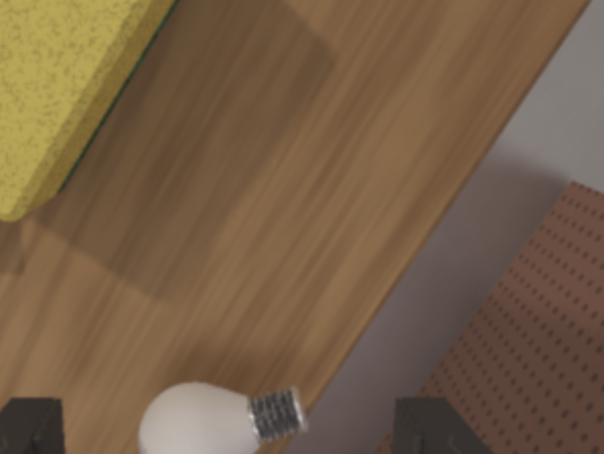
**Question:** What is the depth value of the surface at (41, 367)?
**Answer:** Depth: 180 mm.

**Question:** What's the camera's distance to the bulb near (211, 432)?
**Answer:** Around 160 mm.

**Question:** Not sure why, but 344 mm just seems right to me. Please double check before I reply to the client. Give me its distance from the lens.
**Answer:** Roughly 160 mm.

